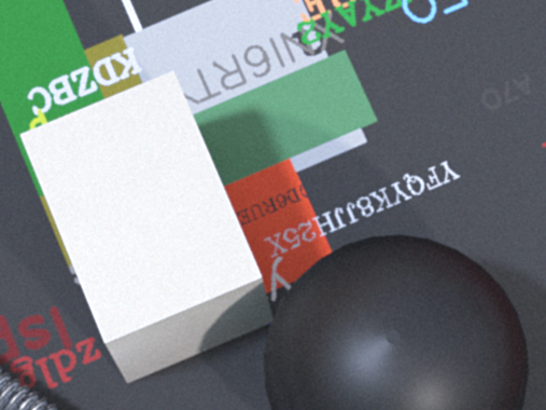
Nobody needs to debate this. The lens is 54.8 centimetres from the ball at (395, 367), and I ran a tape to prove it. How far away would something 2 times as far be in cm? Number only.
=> 109.6
